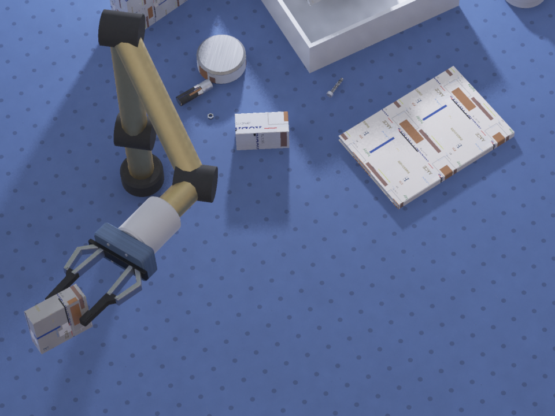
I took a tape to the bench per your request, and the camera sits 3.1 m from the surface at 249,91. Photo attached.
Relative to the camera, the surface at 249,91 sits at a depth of 3.1 m.
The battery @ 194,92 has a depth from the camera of 3.08 m.
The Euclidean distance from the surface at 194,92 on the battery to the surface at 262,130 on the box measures 0.16 m.
